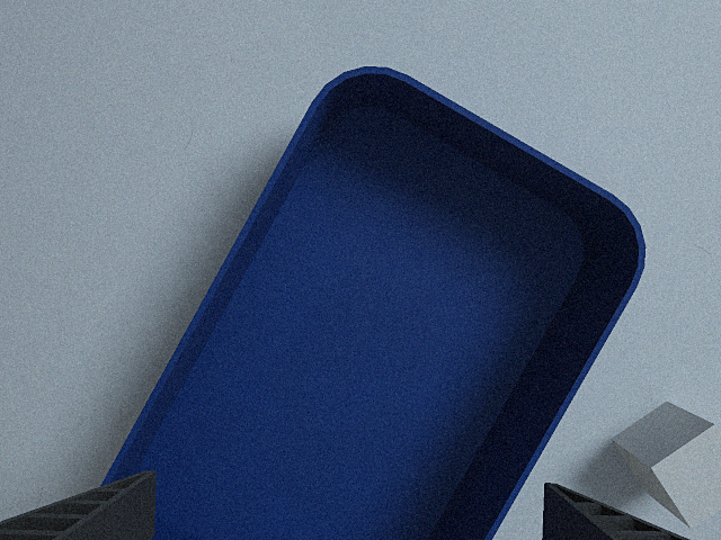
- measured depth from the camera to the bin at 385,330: 0.309m
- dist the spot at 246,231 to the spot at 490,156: 0.138m
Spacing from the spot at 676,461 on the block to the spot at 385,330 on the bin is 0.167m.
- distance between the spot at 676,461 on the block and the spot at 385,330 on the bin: 0.167m
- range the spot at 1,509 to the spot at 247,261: 0.206m
